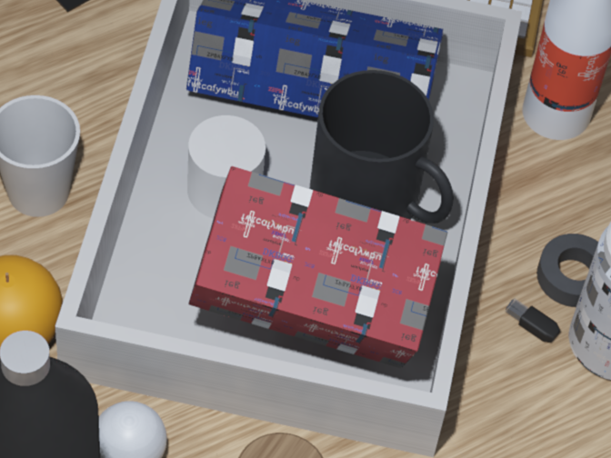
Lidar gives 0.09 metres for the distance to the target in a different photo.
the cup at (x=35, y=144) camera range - 1.65 metres
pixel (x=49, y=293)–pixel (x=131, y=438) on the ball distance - 0.14 metres
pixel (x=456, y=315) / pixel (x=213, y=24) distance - 0.33 metres
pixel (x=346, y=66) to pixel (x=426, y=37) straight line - 0.07 metres
